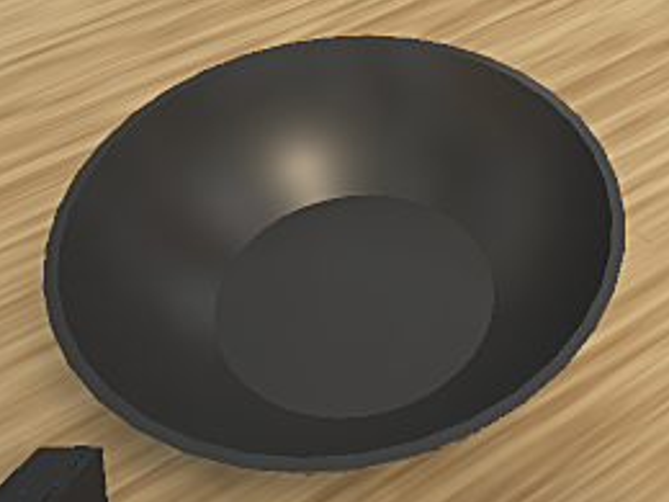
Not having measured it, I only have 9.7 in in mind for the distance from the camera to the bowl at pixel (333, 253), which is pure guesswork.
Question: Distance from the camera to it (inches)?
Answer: 10.6 in

